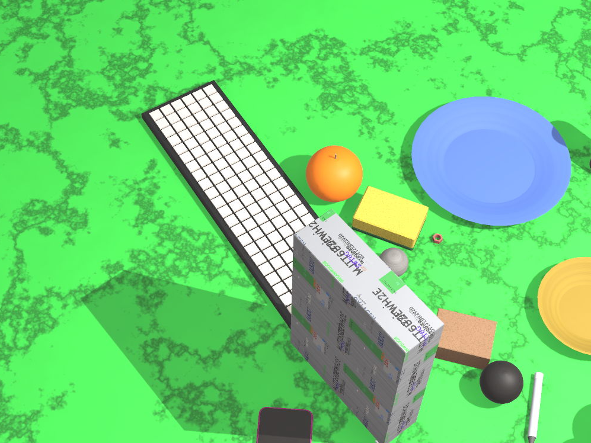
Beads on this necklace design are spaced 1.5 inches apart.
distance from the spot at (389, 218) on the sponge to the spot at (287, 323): 9 inches
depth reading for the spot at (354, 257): 48 inches
